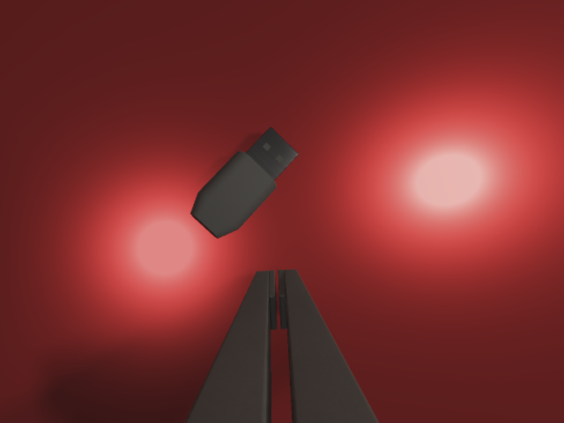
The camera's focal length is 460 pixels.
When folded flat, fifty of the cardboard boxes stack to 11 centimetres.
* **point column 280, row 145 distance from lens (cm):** 14
